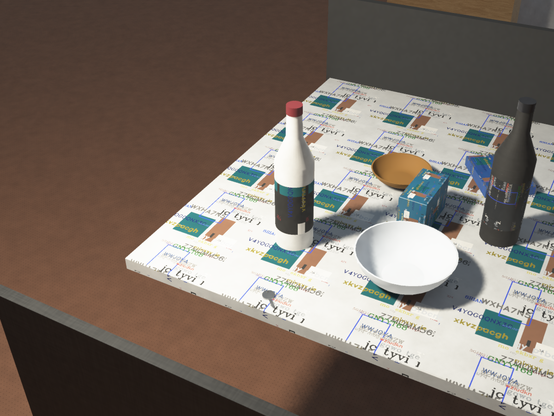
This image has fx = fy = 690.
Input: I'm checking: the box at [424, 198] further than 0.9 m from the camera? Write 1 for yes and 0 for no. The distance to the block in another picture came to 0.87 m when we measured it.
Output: 1
